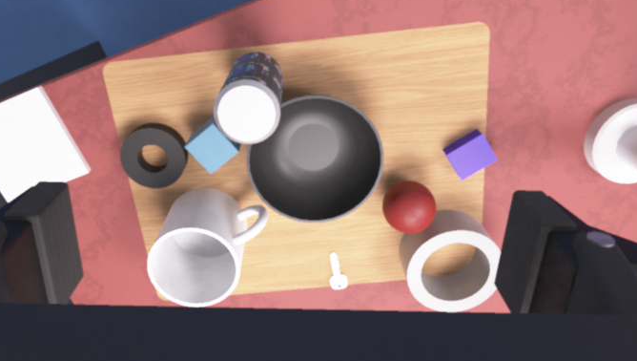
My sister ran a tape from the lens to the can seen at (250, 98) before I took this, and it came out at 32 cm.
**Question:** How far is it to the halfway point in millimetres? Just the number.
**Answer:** 160

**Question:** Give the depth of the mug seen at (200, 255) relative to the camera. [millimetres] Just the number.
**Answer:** 489

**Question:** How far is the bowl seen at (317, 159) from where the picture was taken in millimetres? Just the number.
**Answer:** 454

